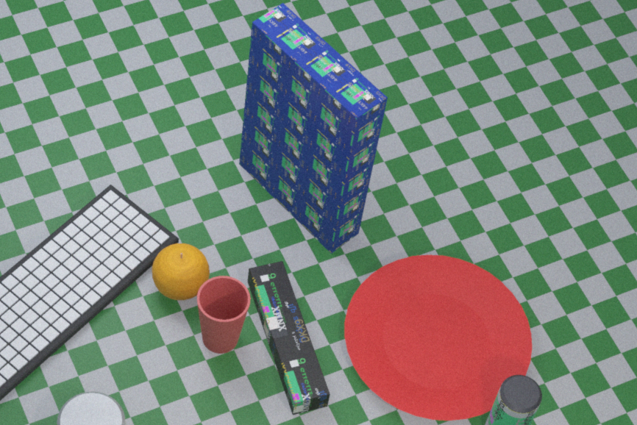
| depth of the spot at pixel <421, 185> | 2.31 m |
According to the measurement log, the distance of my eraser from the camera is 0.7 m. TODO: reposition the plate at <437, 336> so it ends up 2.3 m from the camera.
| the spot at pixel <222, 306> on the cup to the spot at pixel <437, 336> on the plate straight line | 0.29 m |
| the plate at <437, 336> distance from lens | 2.17 m |
